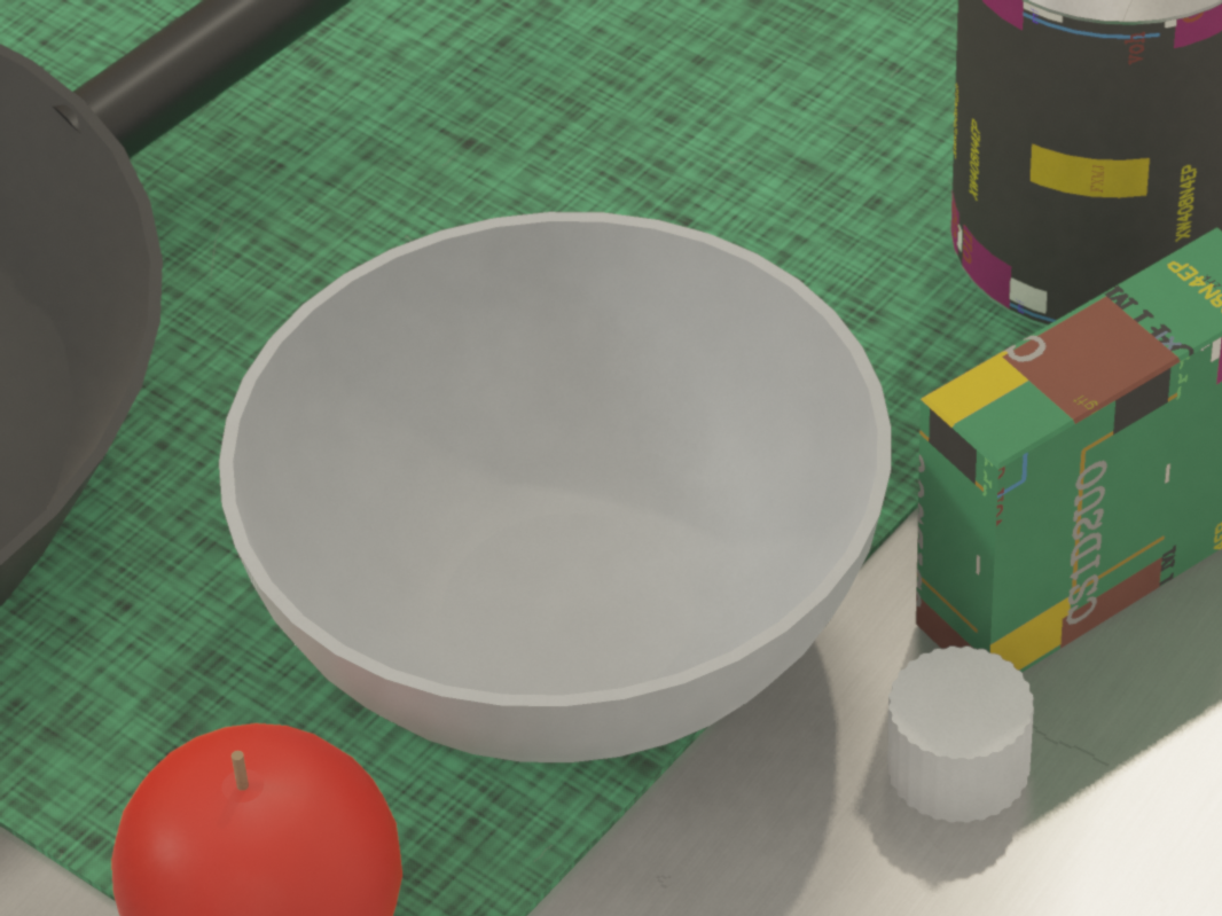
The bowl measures 14.6 centimetres across.
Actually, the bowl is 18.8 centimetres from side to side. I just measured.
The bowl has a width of 18.8 centimetres.
